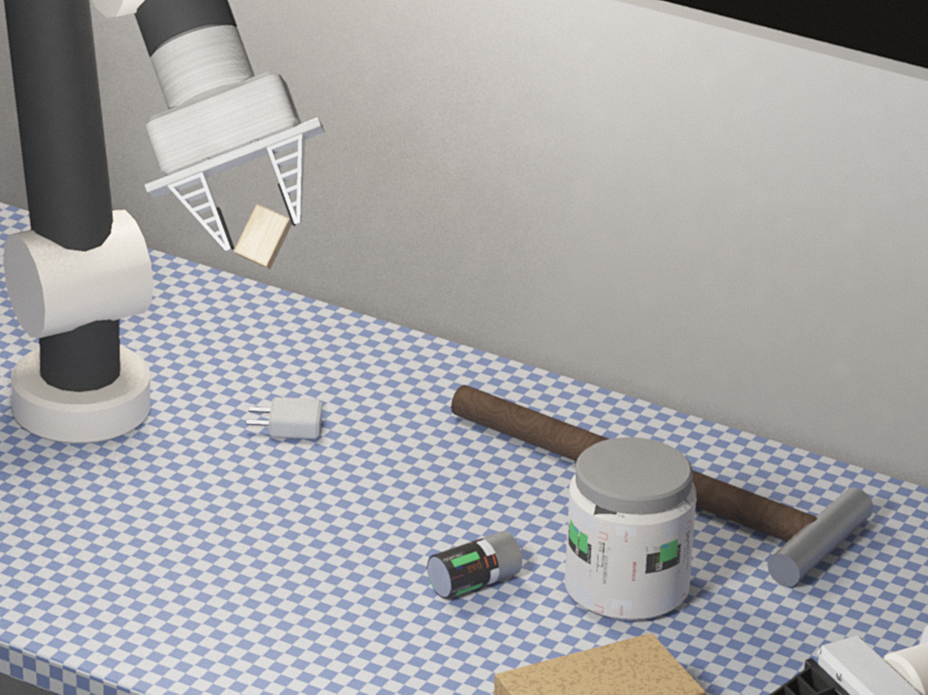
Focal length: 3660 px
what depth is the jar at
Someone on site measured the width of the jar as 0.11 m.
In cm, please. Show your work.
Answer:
Physical size = 11.0 cm (given)
Endpoints: (567, 525), (693, 532)
Size in the image = sqrt((693 - 567)**2 + (532 - 525)**2) = 126 px
Depth = focal length * physical size / size in the image = 3660 * 11.0 / 126 = 319.5 cm
